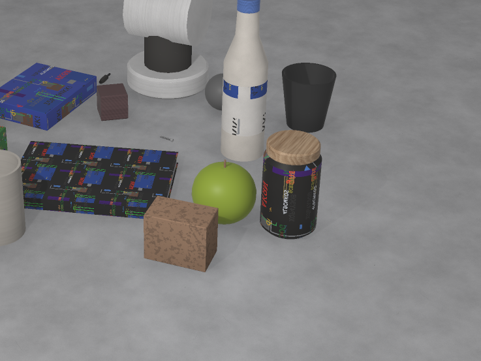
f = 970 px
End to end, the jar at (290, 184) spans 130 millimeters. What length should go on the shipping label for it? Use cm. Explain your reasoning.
Physical size = 13.0 cm (your figure)
There's nothing to calculate: the length is 13.0 cm.
